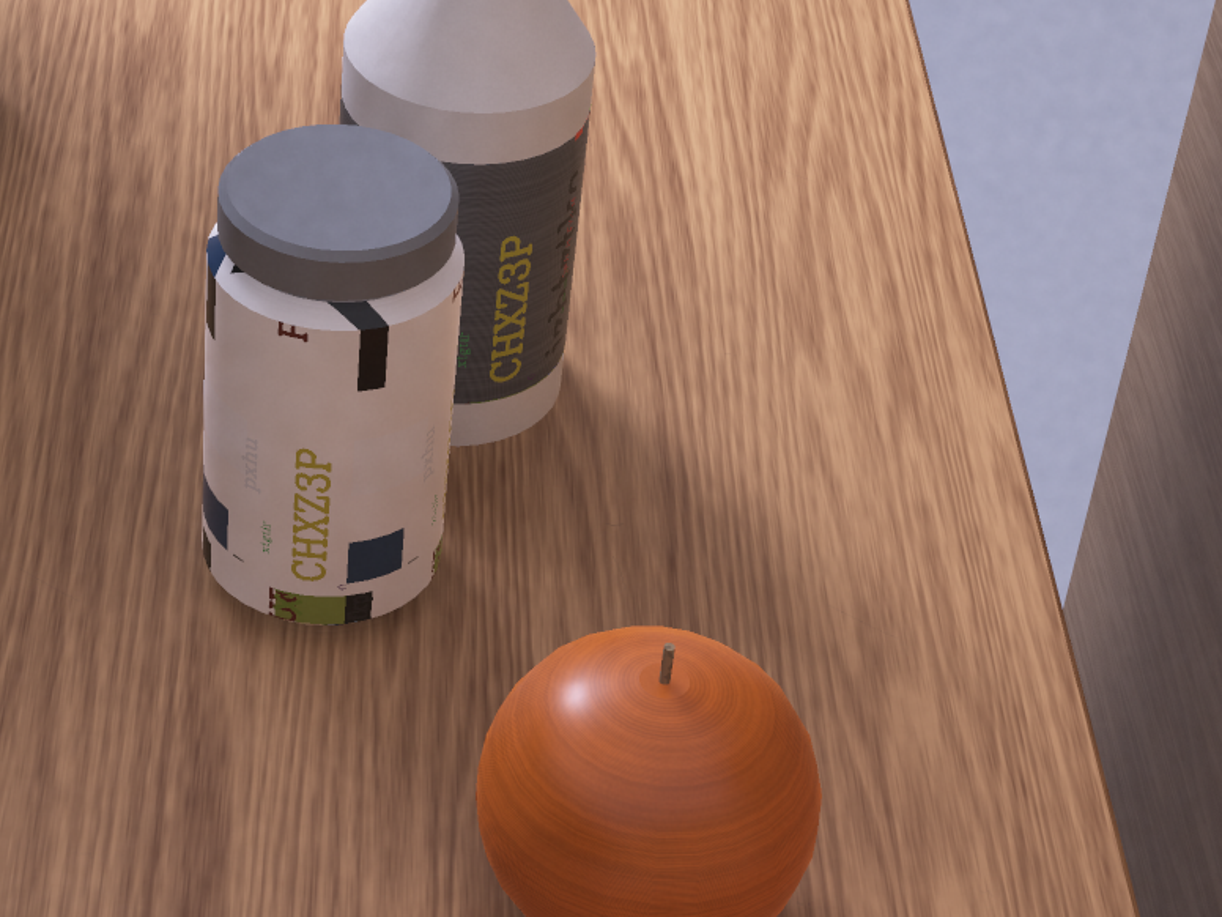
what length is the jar 12.8 centimetres.
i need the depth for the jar 70.1 centimetres.
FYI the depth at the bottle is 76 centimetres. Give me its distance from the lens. 76 centimetres.
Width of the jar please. 6.2 centimetres.
